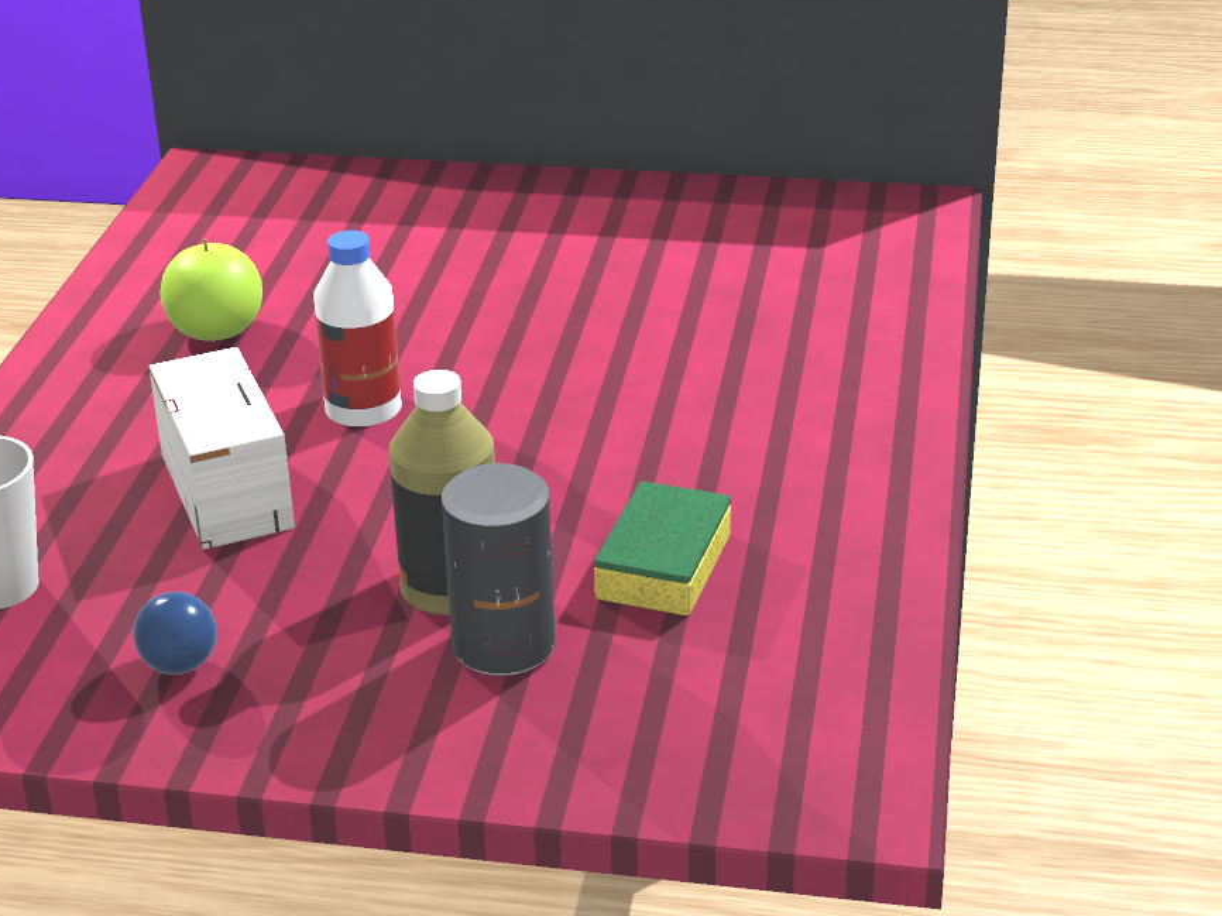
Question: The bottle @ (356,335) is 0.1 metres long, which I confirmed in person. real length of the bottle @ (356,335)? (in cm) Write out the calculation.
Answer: Actual span: about 10.0 cm (from the question)
There's nothing to calculate: the length is 10.0 cm.
